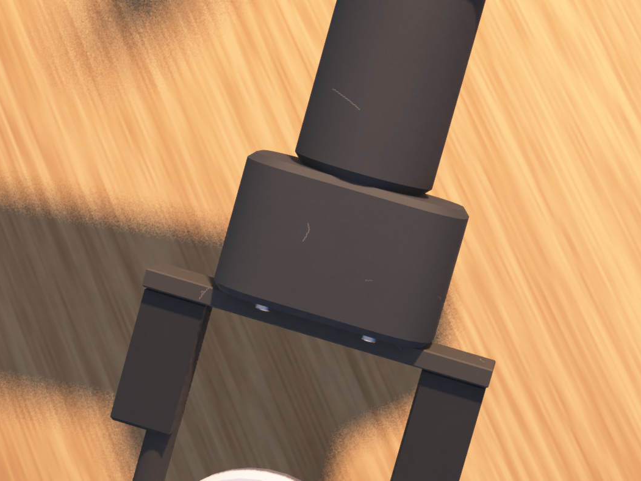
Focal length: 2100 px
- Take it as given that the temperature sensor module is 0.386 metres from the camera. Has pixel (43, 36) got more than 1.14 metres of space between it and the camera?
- no
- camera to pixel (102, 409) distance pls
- about 0.779 metres
